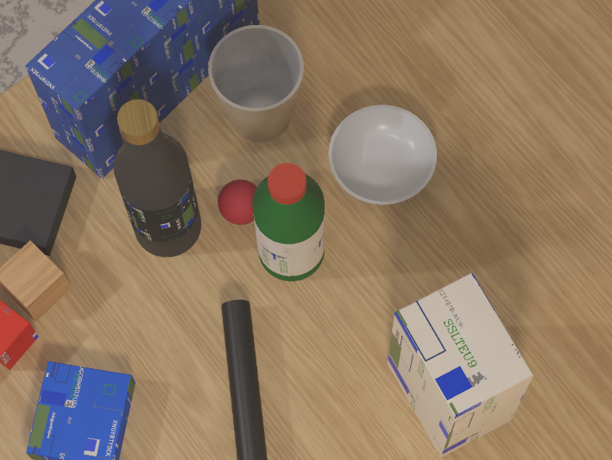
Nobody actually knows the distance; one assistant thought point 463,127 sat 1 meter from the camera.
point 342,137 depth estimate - 1.3 meters.
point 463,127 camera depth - 1.4 meters.
